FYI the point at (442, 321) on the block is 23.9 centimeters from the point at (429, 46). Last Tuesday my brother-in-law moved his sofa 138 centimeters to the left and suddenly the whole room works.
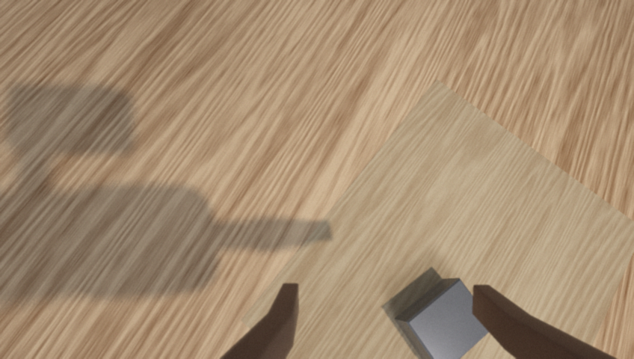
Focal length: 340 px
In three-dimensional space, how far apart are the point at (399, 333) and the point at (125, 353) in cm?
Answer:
18.3 centimetres
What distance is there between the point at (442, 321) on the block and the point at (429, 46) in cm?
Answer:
It's 23.9 centimetres, as stated.
